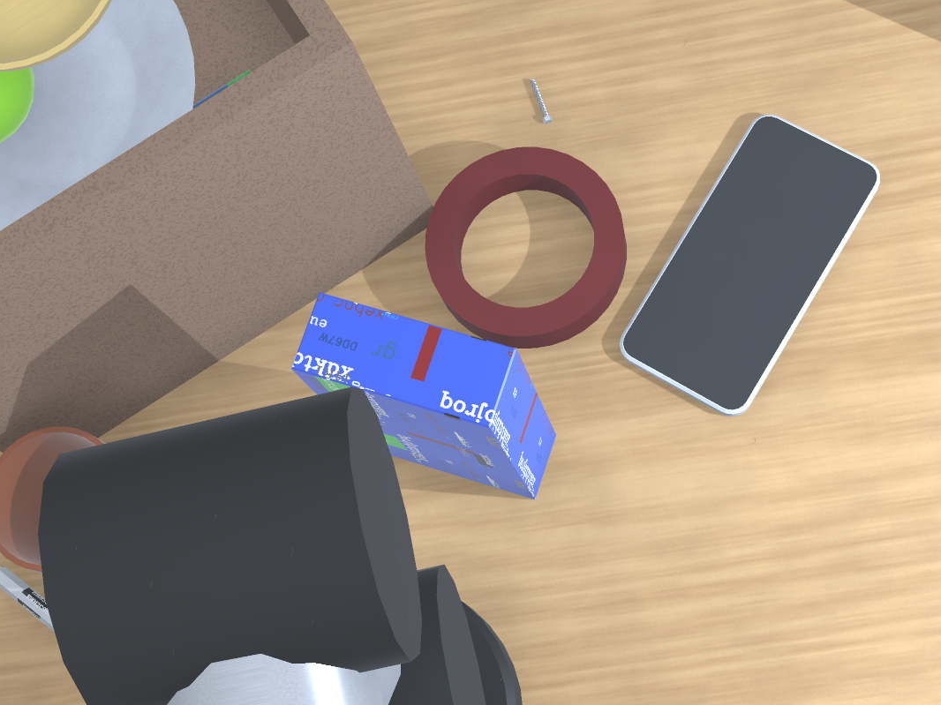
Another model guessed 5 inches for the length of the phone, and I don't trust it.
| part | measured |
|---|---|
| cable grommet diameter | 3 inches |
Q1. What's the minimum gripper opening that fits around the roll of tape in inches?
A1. Approximately 4 inches

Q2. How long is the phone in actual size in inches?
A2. Approximately 6 inches

